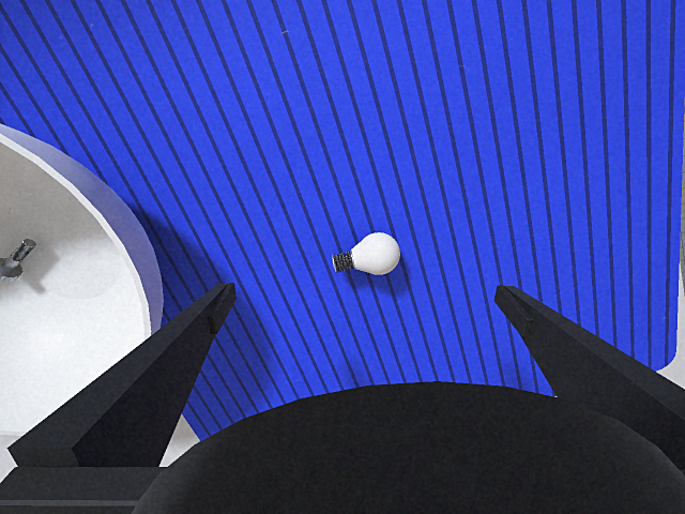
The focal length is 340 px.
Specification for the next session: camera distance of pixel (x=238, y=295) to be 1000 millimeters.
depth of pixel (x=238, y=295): 219 millimeters
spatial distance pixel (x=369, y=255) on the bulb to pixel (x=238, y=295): 93 millimeters
